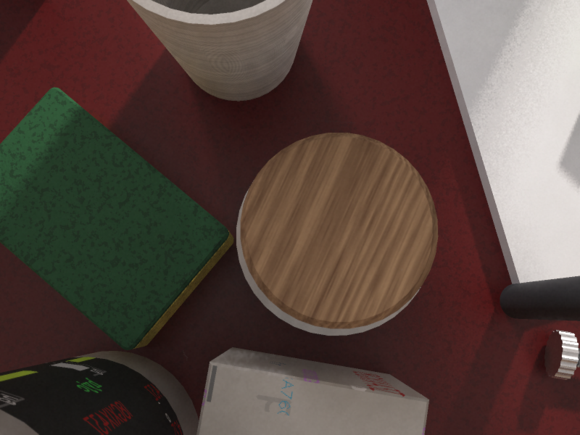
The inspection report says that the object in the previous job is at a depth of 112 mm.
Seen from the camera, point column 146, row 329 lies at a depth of 262 mm.
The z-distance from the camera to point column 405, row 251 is 202 mm.
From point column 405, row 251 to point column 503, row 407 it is 123 mm.
